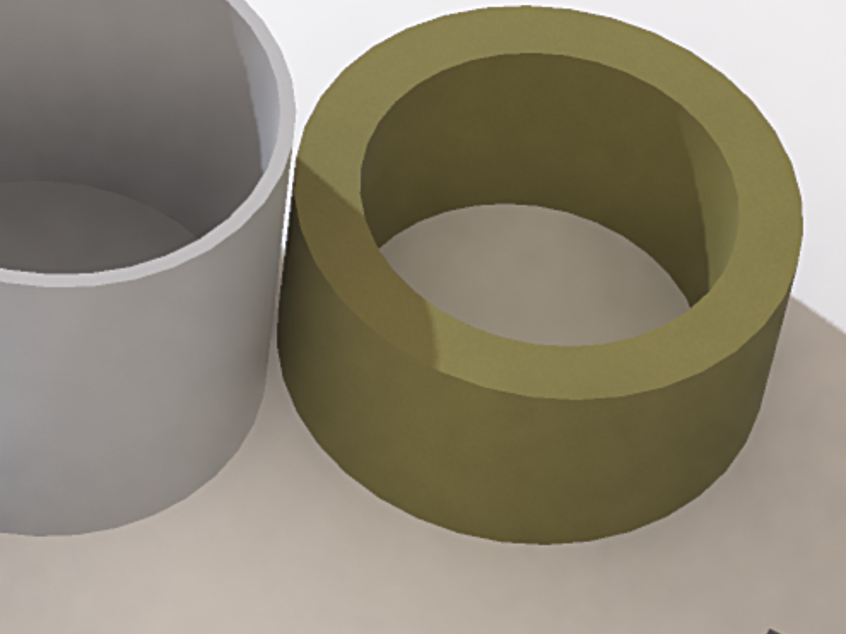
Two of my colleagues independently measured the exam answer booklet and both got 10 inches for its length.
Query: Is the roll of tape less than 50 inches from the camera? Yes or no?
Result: Yes
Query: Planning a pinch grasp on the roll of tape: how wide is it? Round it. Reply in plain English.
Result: Measured across, the roll of tape comes to 4 inches.
